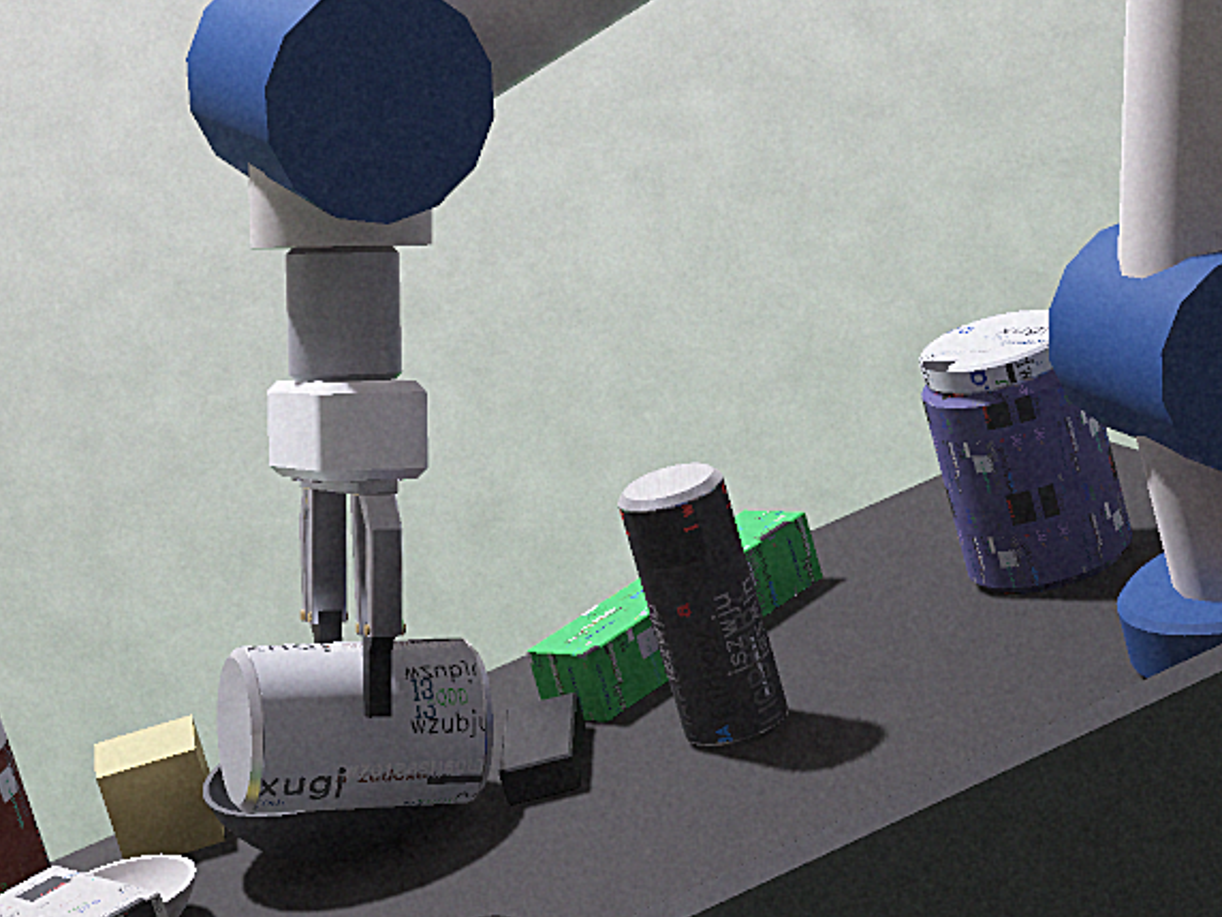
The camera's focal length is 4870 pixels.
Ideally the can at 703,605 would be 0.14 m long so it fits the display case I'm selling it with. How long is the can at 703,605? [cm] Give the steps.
Distance ≈ 237.9 cm
Edge pixels: (664, 468), (742, 743)
Size in pixels = sqrt((742 - 664)^2 + (743 - 468)^2) = 286 px
Physical size = distance * size in pixels / focal length = 237.9 * 286 / 4870 = 14.0 cm
